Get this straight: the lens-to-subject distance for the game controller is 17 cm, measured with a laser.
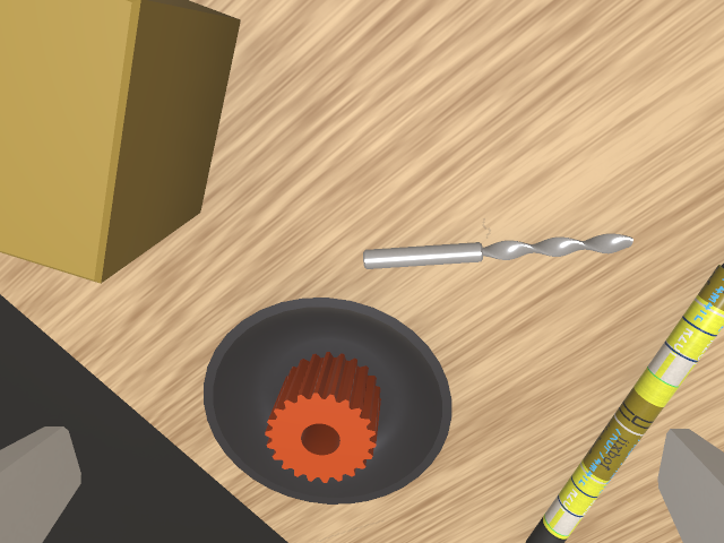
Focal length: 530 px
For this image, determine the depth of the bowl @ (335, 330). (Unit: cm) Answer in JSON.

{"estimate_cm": 17}

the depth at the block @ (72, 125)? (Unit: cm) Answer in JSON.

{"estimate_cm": 10}

